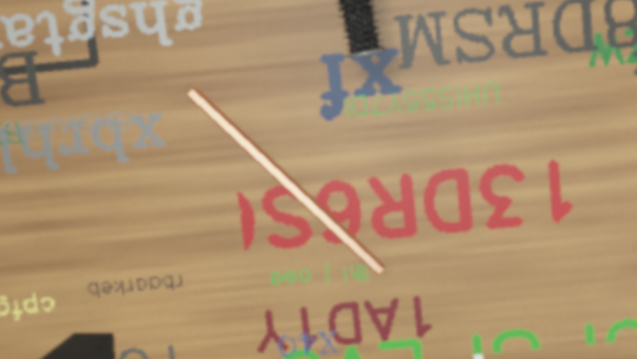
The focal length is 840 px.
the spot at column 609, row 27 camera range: 7.7 in
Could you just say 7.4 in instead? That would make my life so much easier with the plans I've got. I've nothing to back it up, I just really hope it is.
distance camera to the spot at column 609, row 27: 7.7 in
